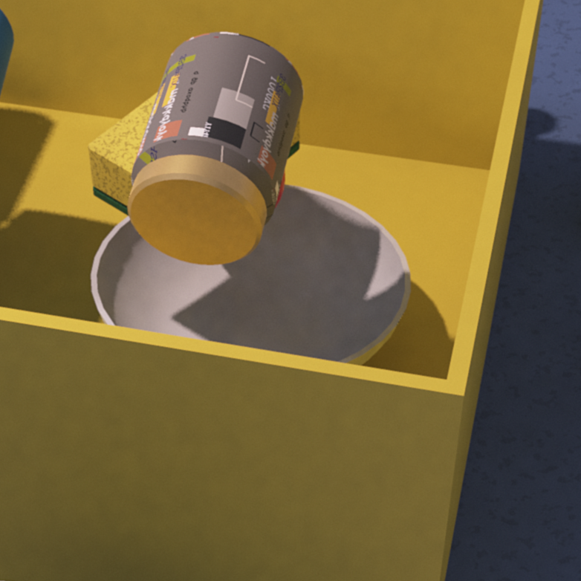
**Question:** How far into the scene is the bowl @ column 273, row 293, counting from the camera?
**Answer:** roughly 93 centimetres

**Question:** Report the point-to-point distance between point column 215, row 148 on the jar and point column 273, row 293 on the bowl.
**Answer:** roughly 20 centimetres

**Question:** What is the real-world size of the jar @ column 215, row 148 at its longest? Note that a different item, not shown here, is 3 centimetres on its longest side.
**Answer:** roughly 11 centimetres

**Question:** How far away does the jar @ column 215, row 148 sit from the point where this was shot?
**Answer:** roughly 74 centimetres

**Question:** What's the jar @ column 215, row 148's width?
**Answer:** roughly 7 centimetres

